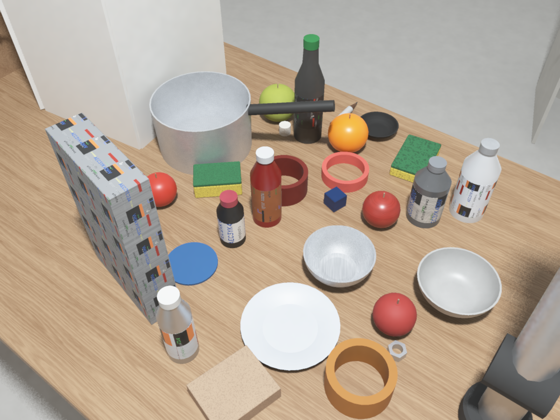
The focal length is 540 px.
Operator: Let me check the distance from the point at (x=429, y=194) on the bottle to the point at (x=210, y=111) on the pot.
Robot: 53.4 centimetres.
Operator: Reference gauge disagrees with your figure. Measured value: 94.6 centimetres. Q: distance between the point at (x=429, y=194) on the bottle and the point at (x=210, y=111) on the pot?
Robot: 94.6 centimetres.
